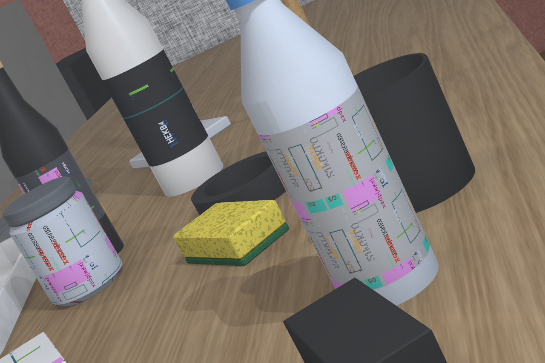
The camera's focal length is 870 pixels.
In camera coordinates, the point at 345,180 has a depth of 49.6 centimeters.
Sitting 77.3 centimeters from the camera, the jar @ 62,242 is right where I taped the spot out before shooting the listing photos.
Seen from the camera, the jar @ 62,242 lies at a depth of 77.3 centimeters.
